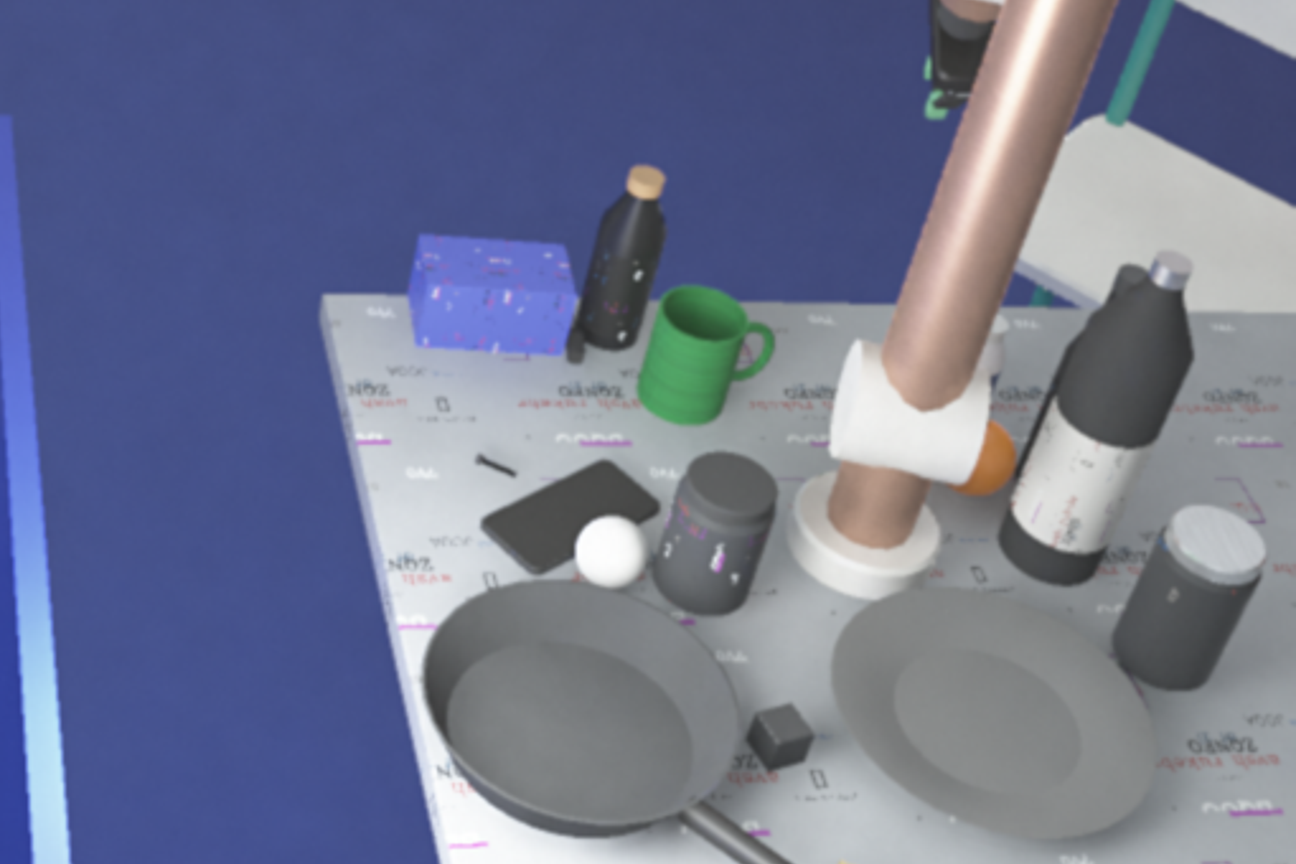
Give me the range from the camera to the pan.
1.81 m
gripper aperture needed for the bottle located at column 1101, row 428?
0.08 m
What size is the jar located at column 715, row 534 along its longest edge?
0.13 m
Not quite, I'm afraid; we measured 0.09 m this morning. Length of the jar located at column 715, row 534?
0.09 m
